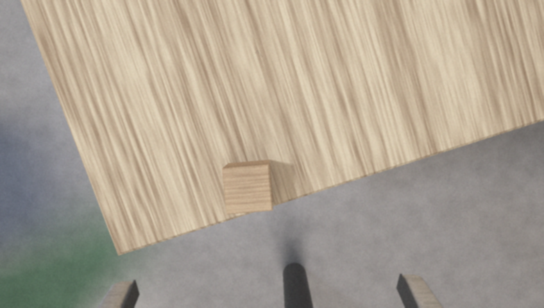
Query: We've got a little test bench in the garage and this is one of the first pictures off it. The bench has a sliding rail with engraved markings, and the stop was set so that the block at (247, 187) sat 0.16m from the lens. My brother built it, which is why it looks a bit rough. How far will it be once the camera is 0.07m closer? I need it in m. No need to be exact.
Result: 0.09m.
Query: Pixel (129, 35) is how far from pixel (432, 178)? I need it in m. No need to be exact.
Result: Around 0.96m.
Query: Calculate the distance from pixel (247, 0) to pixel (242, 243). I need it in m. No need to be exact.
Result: Around 0.88m.
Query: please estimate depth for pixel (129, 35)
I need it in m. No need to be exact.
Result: Around 0.18m.
